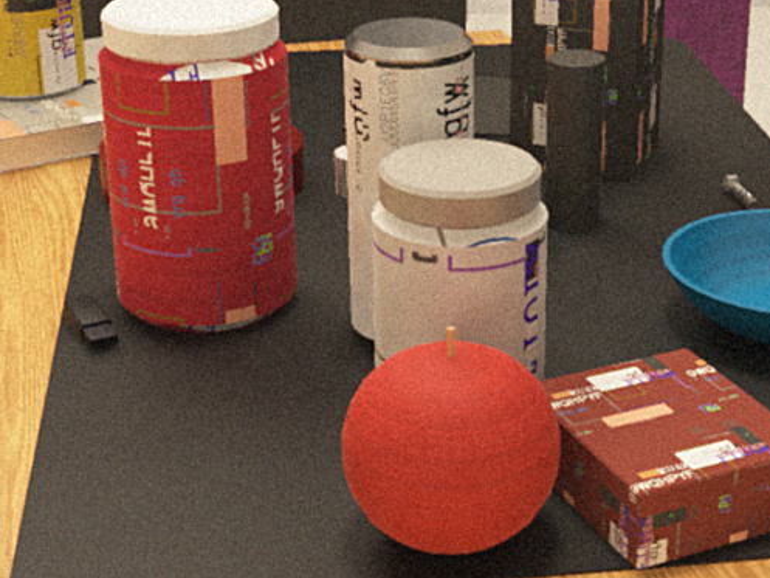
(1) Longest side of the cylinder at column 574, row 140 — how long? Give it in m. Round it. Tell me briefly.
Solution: The span of the cylinder at column 574, row 140 along its longest direction is 0.09 m.
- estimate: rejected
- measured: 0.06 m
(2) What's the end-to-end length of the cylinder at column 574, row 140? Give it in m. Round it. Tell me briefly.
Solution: The longest visible dimension of the cylinder at column 574, row 140 is 0.06 m.
